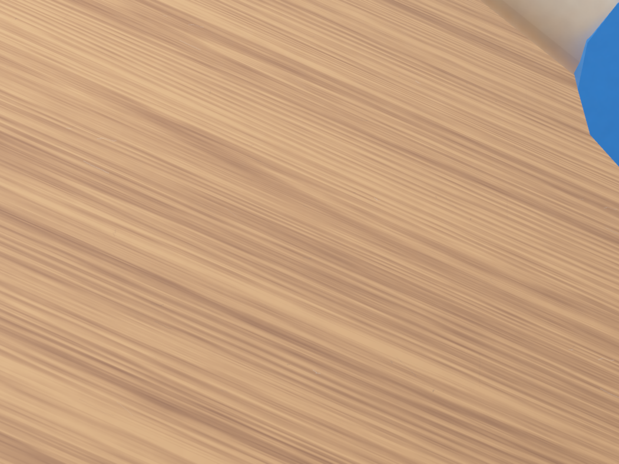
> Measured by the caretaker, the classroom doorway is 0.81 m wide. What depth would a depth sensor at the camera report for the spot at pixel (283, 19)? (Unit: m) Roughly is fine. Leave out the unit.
1.95
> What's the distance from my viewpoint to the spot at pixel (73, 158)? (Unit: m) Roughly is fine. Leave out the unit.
1.47
